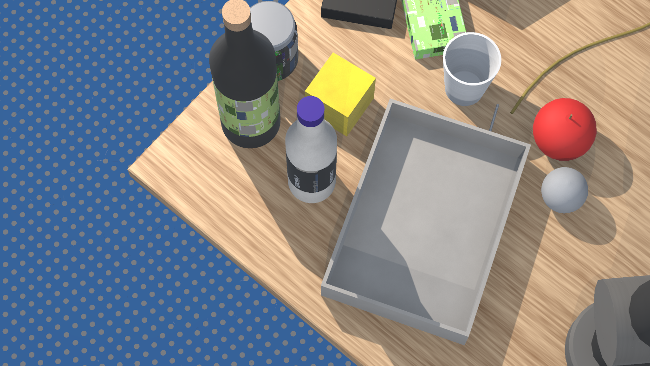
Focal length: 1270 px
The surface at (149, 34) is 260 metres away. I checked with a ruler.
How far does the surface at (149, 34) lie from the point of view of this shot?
That 260 metres doesn't fit this picture. I'd estimate 2.58 metres.
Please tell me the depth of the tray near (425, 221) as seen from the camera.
Close to 1.57 metres.
